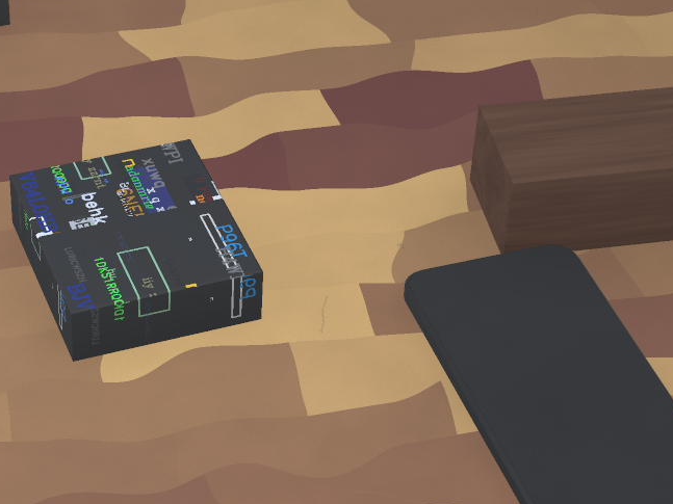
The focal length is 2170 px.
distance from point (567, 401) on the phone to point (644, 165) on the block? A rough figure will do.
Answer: 11 cm
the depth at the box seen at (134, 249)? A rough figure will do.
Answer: 81 cm
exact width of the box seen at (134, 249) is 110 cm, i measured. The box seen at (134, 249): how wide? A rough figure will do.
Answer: 110 cm can't be right. It looks like about 8 cm.
